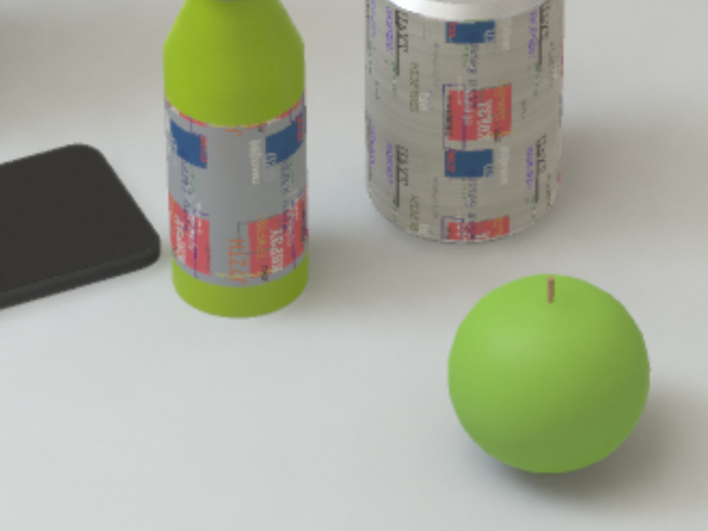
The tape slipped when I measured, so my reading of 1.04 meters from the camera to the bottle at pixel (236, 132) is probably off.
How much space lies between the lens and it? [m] 1.56 meters.
